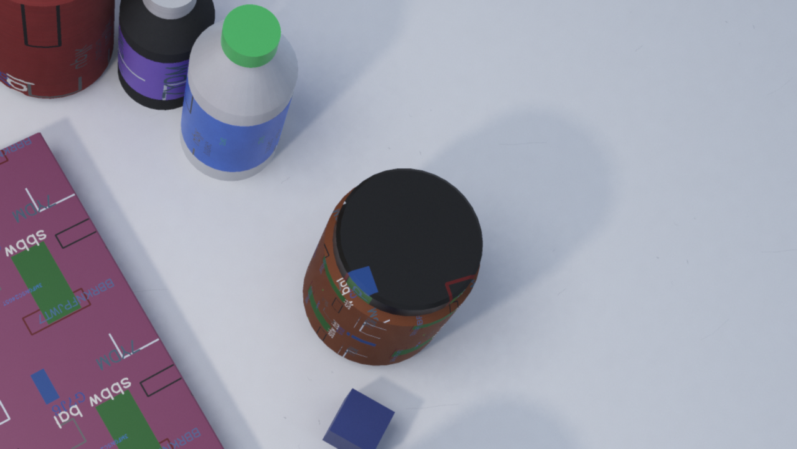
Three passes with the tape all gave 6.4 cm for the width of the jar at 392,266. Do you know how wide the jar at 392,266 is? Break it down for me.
Physical size = 6.4 cm (as stated)
Answer: 6.4 cm
